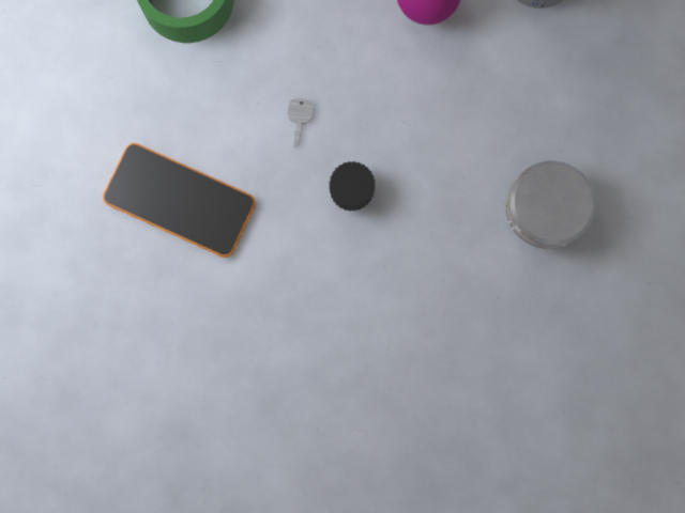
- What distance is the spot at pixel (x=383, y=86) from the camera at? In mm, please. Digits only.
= 1084
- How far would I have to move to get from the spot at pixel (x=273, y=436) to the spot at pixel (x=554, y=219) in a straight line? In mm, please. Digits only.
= 350
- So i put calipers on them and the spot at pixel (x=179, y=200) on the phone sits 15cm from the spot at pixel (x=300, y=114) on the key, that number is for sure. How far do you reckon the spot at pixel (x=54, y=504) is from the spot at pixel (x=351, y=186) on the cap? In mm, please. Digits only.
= 425
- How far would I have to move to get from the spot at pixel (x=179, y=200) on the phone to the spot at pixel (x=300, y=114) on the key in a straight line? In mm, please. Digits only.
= 150
